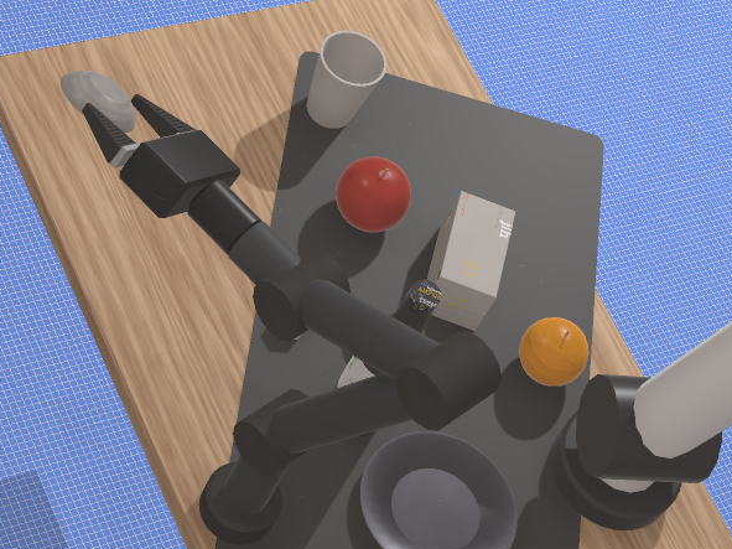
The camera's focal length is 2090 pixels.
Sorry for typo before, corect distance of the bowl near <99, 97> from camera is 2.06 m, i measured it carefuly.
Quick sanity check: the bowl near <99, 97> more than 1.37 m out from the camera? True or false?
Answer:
true
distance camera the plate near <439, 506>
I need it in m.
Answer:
2.35
